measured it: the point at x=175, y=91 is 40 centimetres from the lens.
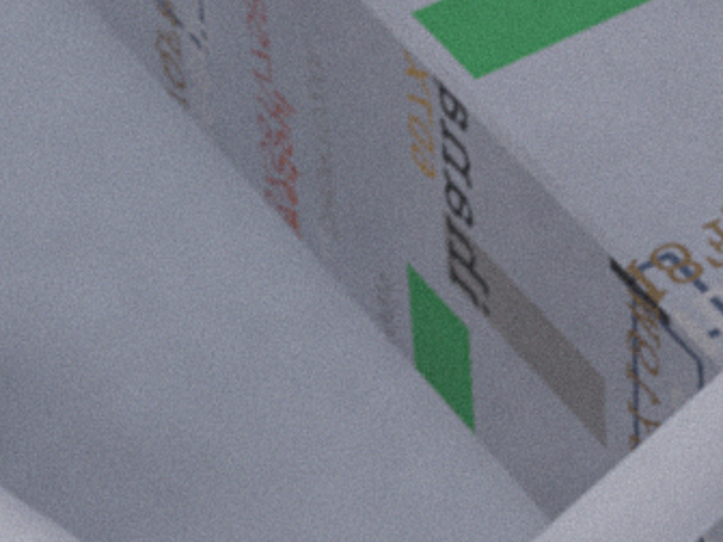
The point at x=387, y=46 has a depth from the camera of 34.5 centimetres.
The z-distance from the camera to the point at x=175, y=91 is 40 centimetres.
